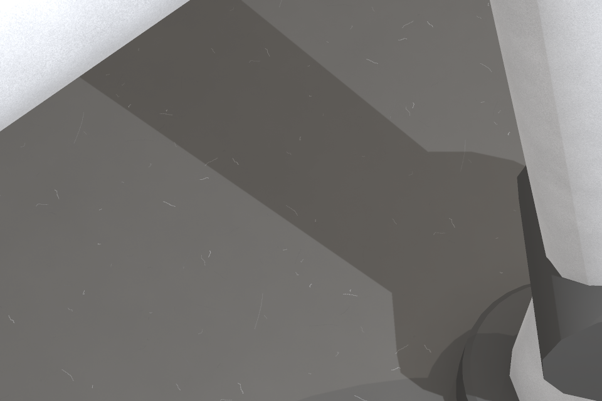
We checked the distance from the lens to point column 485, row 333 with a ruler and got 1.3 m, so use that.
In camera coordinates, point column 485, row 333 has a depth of 1.3 m.
